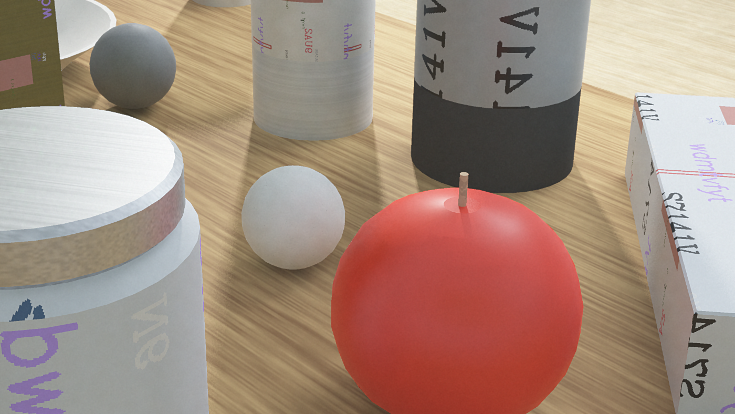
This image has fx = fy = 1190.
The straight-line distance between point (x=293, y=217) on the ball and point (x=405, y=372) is 11 cm.
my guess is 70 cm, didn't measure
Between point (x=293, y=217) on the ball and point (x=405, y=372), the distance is 11 cm.
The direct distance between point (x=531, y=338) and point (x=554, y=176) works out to 21 cm.
